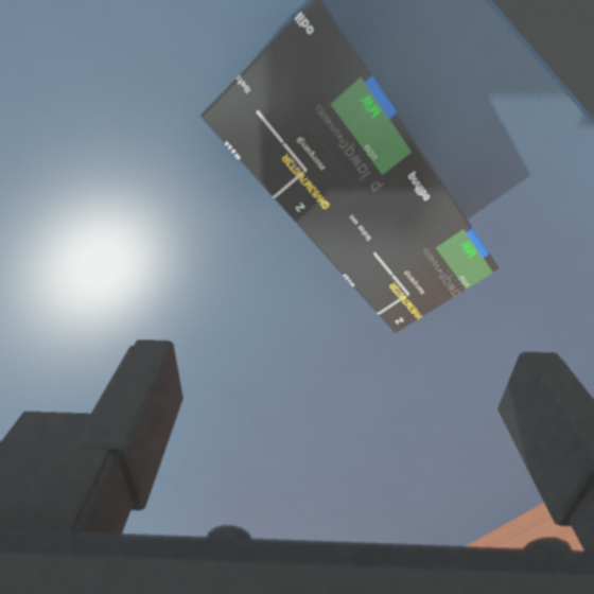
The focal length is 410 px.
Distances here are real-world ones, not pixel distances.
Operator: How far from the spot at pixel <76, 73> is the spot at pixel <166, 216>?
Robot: Roughly 2.2 inches.
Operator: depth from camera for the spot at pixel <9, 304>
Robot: Roughly 7.5 inches.
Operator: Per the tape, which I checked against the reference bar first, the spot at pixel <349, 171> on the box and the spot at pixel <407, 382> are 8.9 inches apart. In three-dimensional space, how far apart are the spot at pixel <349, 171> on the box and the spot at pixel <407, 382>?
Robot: 8.9 inches.
